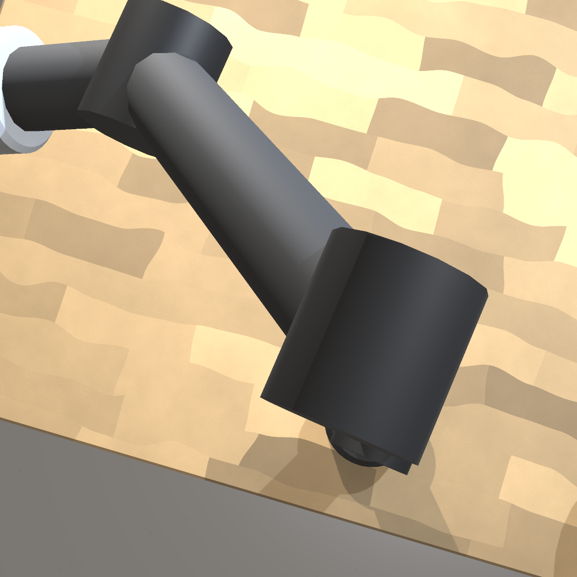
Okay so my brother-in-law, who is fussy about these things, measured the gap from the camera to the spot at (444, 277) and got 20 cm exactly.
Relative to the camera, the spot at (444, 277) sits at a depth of 20 cm.
